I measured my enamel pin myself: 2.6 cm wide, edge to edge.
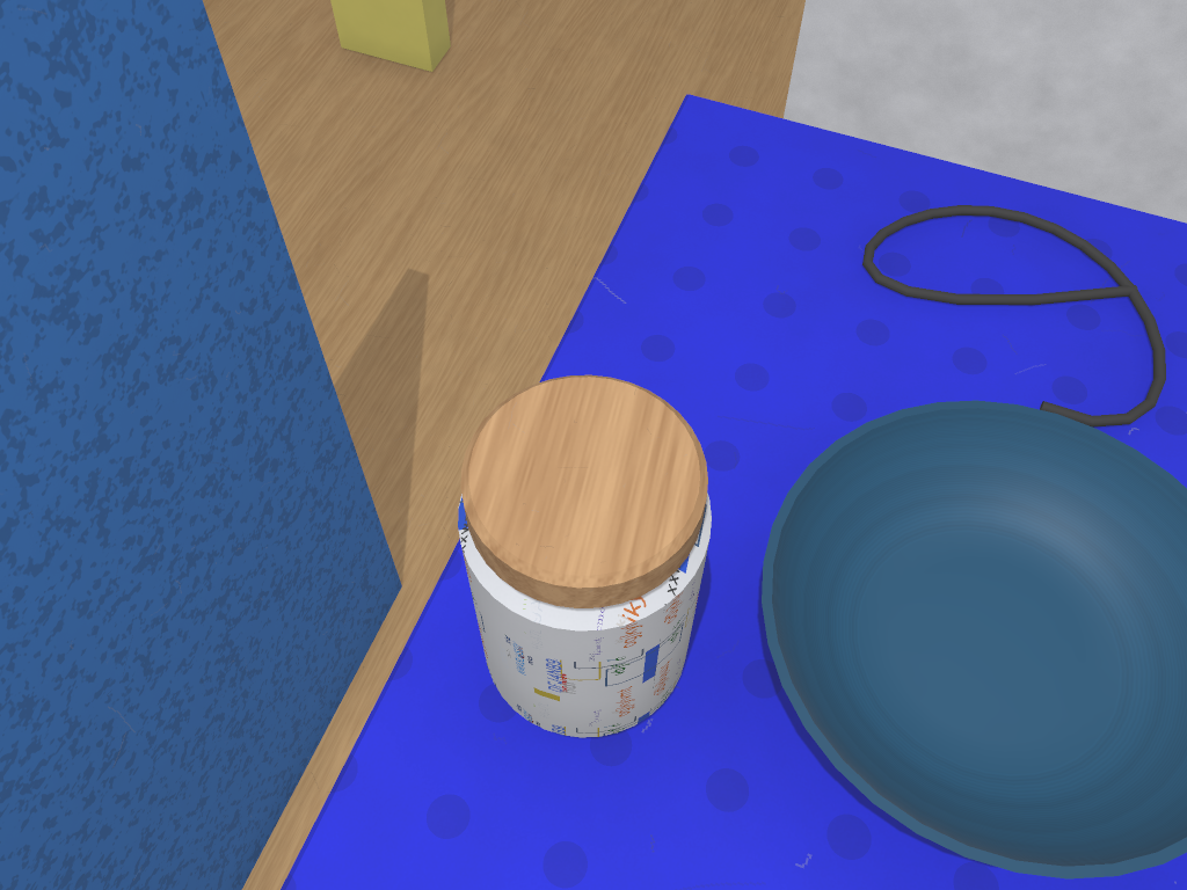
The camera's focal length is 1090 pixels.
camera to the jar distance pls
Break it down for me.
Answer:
True span ≈ 5.7 cm
Edges: (464, 556), (705, 556)
Span in pixels = 705 − 464 = 241 px
Depth = focal length × true span ÷ span in pixels = 1090 × 5.7 ÷ 241 = 25.8 cm
